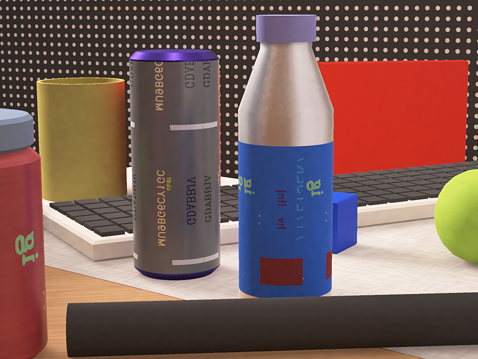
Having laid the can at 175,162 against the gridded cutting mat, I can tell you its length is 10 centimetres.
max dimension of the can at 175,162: 10 centimetres
